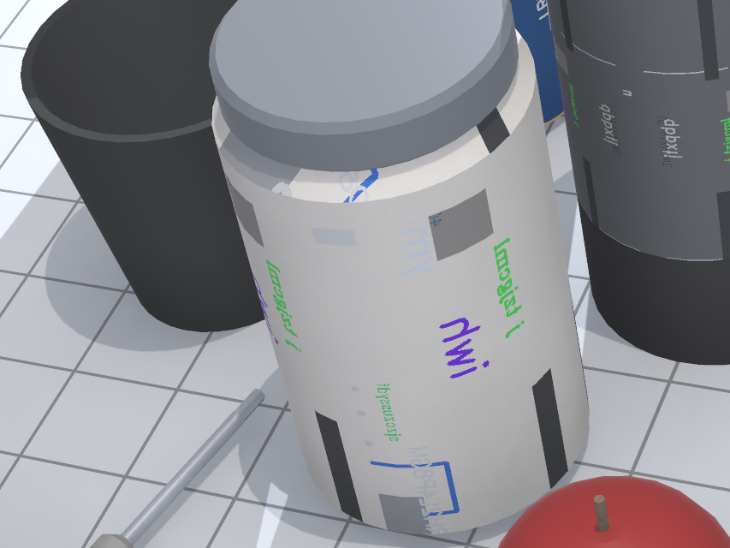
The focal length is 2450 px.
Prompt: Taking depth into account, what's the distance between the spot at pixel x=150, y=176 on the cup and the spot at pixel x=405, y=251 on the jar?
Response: They're about 11.8 cm apart.

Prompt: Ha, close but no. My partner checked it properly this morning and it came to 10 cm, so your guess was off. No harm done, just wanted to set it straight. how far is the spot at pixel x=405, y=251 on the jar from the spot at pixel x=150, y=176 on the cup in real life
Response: According to the information above, 10 cm.

